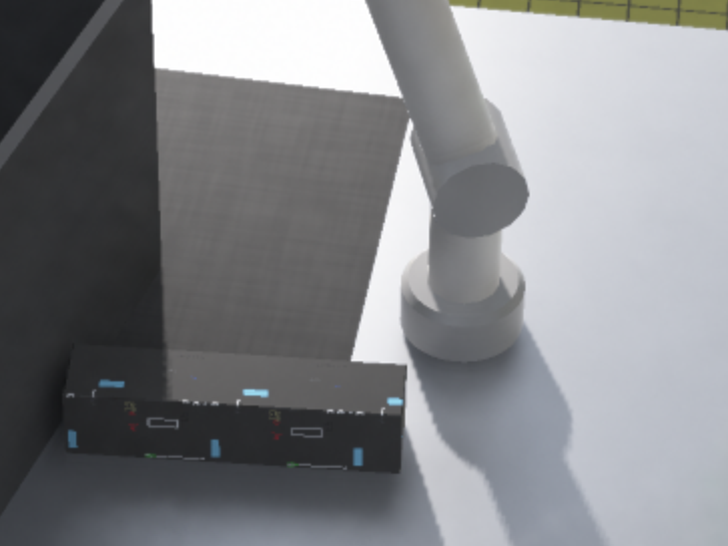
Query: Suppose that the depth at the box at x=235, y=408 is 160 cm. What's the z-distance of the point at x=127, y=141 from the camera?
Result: 163 cm
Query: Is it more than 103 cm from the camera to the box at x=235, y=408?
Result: Yes
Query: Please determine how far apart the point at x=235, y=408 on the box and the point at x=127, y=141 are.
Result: 15 cm
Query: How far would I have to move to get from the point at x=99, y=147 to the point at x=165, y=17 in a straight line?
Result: 31 cm
